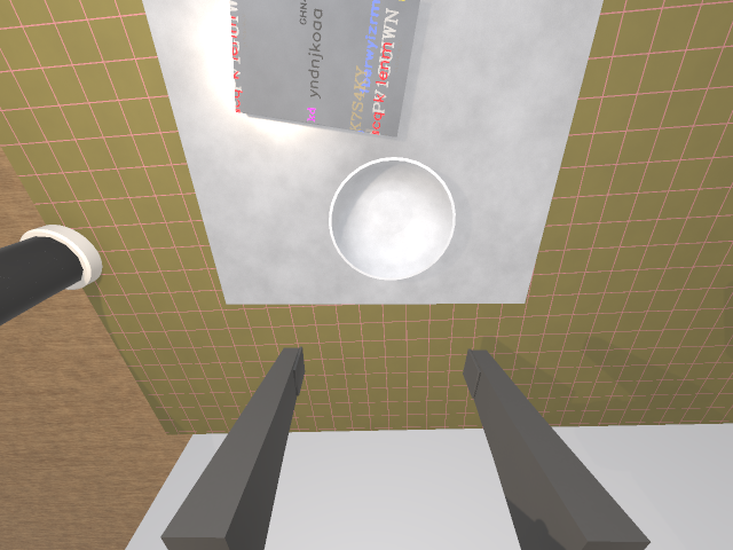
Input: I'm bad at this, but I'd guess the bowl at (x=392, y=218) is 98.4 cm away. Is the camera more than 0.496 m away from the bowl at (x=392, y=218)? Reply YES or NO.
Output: NO
